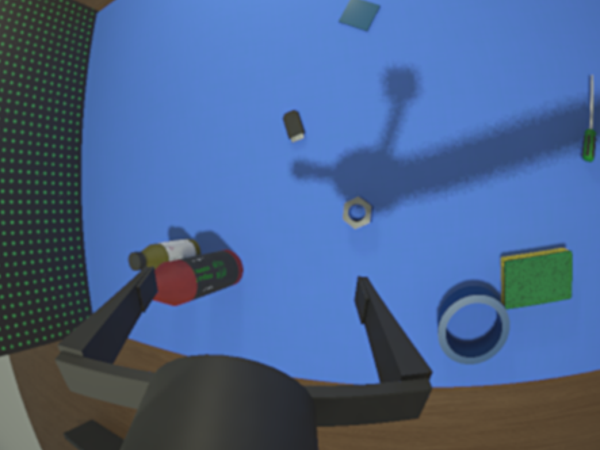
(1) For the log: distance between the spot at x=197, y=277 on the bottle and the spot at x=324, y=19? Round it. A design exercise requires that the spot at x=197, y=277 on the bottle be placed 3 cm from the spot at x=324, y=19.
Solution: 44 cm
